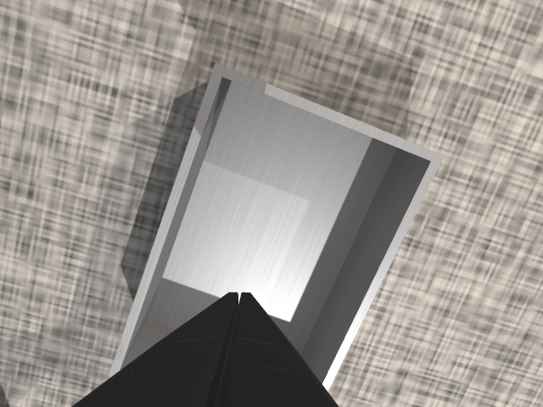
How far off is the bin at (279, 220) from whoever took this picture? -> Approximately 23.2 cm.
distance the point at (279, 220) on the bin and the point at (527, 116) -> Approximately 14.2 cm.
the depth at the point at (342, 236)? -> Approximately 23.5 cm.
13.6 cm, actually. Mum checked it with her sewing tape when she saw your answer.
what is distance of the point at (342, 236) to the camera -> 13.6 cm.
